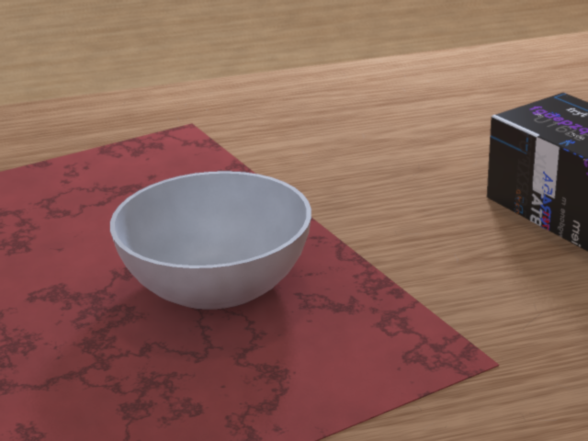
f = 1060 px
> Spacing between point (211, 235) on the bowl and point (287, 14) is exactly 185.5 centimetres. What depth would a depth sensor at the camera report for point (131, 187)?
60.5 centimetres.
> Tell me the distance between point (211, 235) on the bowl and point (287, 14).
185.5 centimetres.
